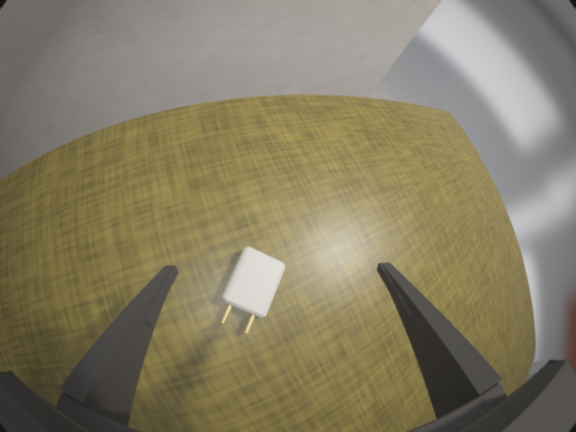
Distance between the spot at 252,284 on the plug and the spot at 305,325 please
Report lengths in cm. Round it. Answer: 6 cm.
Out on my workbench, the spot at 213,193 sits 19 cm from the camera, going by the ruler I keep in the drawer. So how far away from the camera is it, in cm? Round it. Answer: 19 cm.
